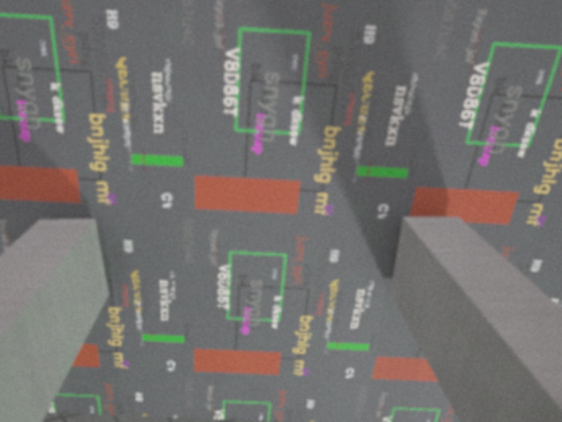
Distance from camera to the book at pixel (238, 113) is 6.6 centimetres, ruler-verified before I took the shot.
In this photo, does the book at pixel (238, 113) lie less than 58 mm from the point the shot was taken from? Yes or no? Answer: No.
